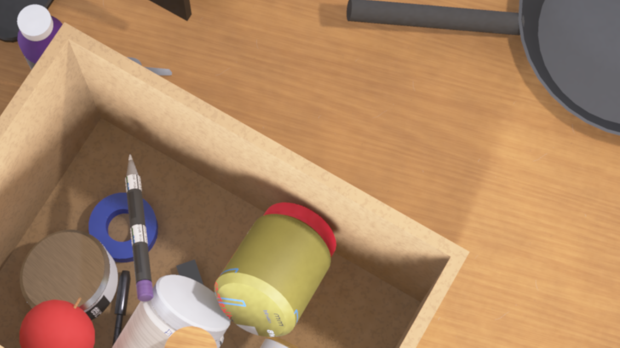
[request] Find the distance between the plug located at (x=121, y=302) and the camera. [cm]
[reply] 123.5 cm
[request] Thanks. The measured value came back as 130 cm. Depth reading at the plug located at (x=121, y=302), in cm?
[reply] 130 cm
